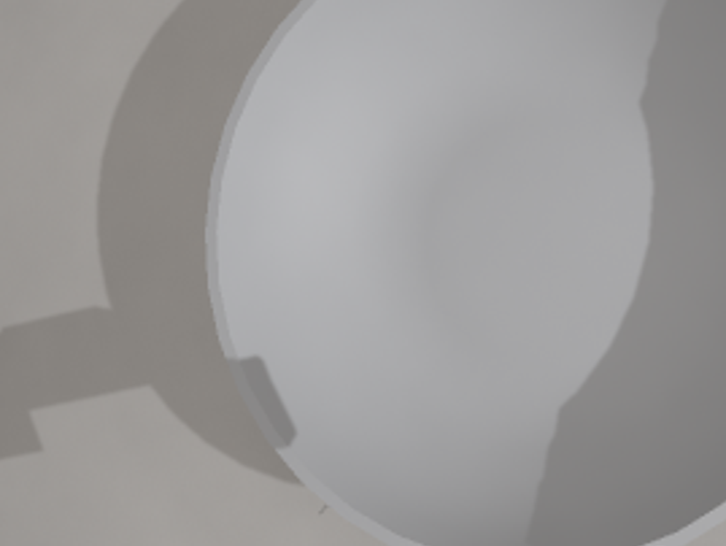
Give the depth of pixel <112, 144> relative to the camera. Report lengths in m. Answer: 0.293m
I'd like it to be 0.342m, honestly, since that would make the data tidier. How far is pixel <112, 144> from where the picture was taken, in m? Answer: 0.293m
